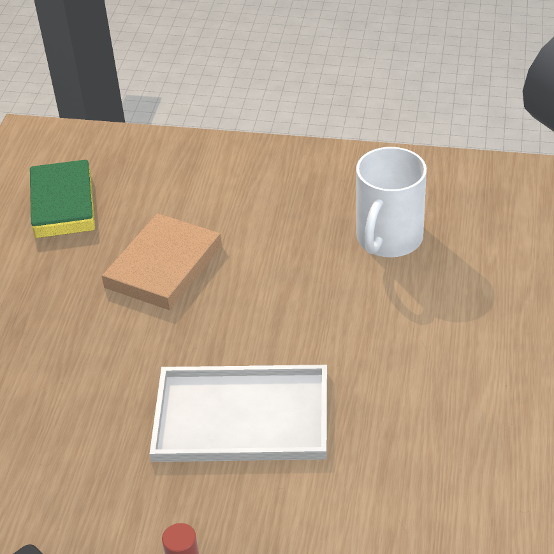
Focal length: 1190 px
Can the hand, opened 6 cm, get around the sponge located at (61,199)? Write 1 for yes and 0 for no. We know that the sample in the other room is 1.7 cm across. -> 0
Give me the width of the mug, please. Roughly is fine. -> About 8 cm.
